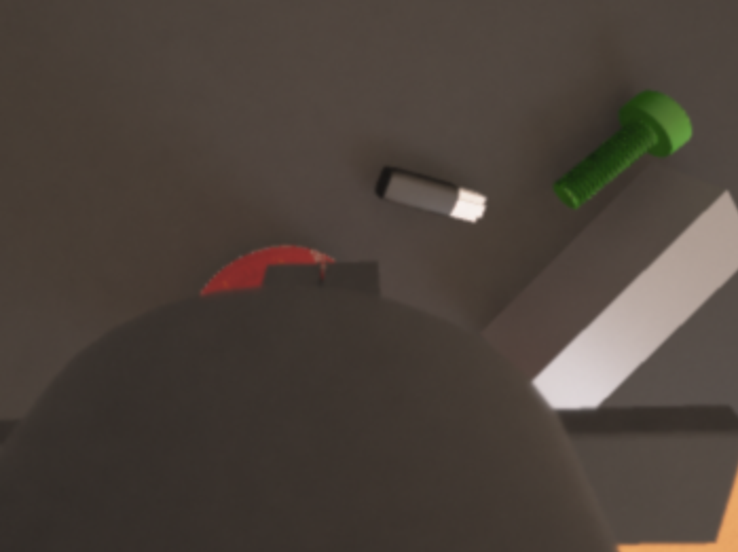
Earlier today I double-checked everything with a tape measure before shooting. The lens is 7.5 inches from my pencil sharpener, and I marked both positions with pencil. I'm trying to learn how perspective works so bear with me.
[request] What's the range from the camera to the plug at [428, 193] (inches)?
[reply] 9 inches
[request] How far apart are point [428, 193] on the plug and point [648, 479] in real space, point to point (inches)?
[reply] 7 inches
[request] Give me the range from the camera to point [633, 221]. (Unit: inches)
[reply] 11 inches
